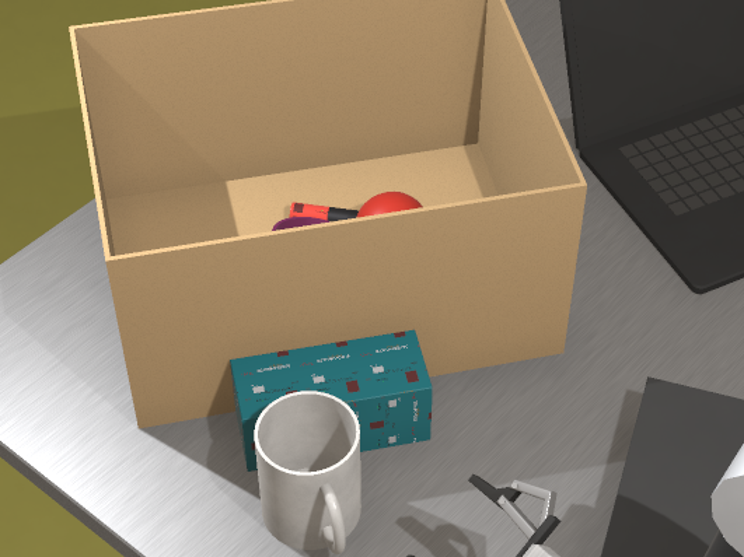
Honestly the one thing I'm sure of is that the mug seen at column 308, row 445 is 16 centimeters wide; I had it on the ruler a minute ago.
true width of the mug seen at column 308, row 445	16 centimeters
